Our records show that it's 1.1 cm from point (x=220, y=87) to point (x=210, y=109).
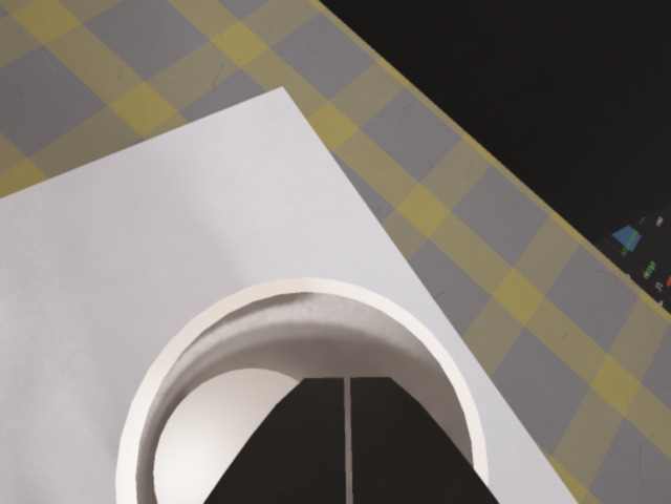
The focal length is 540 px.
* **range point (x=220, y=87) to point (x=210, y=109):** 1.1 cm
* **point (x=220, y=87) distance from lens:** 20.3 cm
